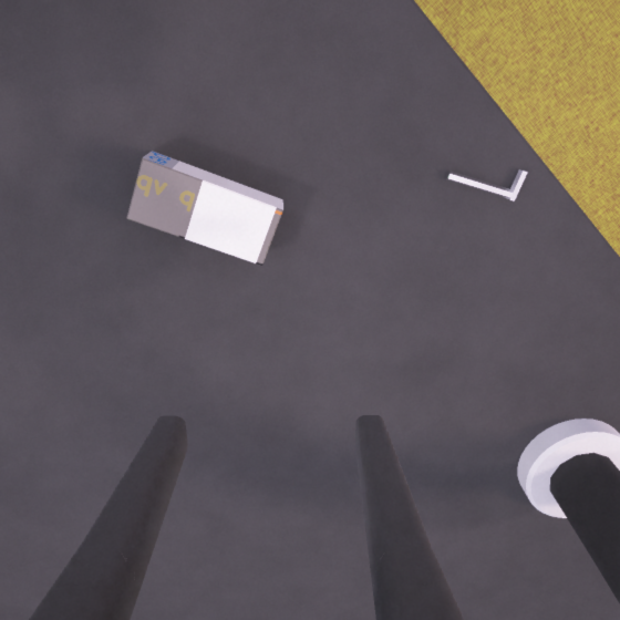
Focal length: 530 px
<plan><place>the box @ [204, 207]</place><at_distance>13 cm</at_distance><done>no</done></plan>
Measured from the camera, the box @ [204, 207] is 31.4 cm away.
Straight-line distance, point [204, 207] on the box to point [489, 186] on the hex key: 18 cm.
